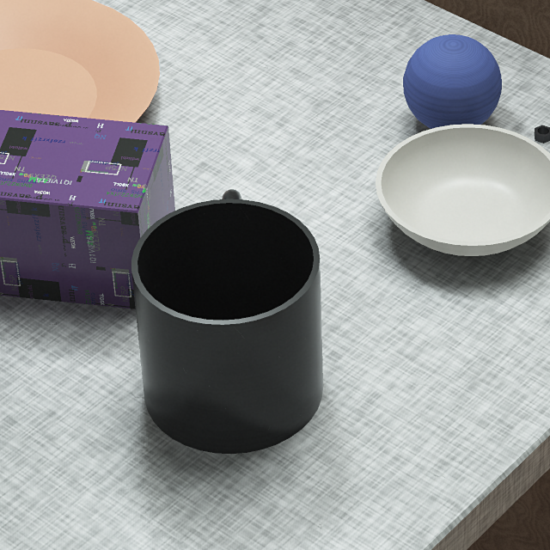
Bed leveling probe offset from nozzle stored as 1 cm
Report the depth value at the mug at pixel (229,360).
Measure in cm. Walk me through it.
Real size ≈ 8.9 cm
Edge pixels: (137, 331), (320, 312)
Apparent size = √((320 - 137)² + (331 - 312)²) = 184 px
Focal length ≈ 2280 px
Depth = focal length × real size / apparent size = 2280 × 8.9 / 184 = 110.3 cm
